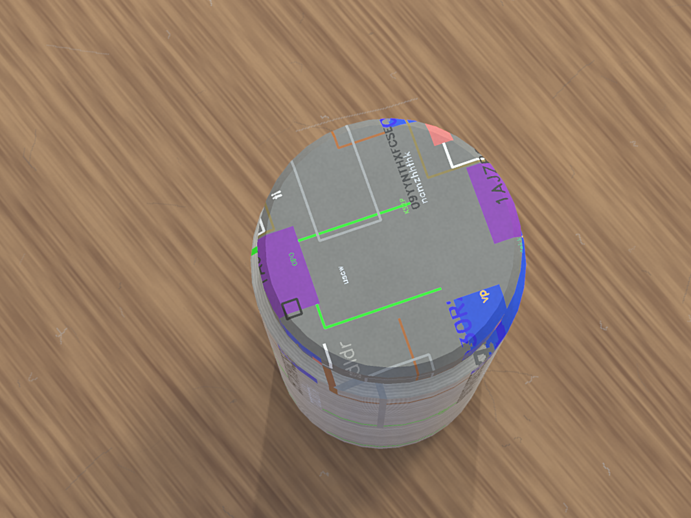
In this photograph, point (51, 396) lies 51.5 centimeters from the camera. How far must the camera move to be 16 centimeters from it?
35.5 centimeters
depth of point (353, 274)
approx. 36.7 centimeters
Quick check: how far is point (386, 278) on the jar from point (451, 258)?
approx. 1.5 centimeters
